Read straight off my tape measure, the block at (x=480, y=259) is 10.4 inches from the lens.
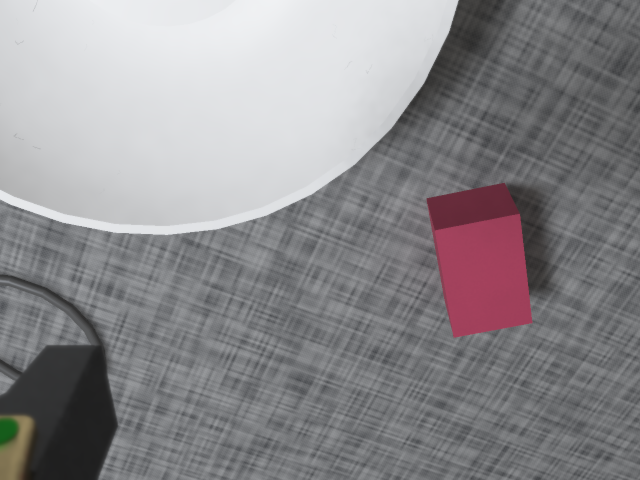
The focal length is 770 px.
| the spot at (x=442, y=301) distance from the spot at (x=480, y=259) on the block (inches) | 1.7 |
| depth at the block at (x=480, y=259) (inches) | 10.4 |
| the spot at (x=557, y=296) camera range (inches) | 11.9 |
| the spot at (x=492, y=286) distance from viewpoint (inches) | 10.6 |
